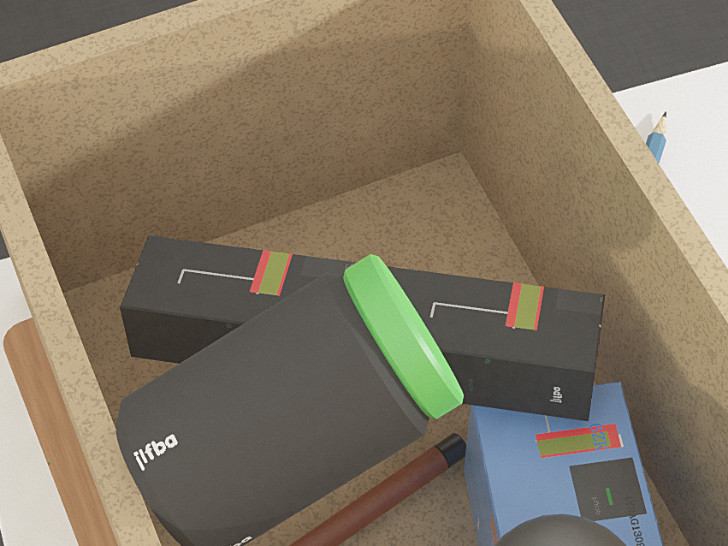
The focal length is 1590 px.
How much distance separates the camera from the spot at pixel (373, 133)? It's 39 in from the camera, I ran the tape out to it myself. Based on your figure, 39 in.
